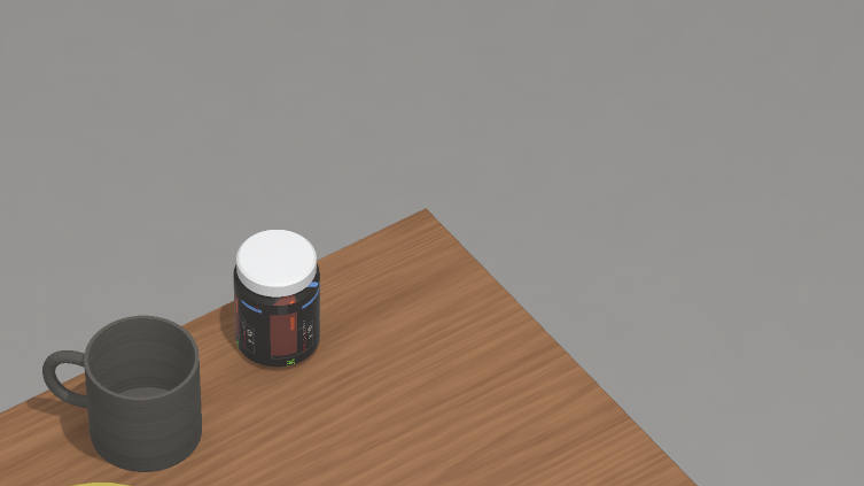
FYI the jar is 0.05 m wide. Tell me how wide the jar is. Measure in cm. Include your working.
True span ~ 5.0 cm (as stated)
Answer: 5.0 cm
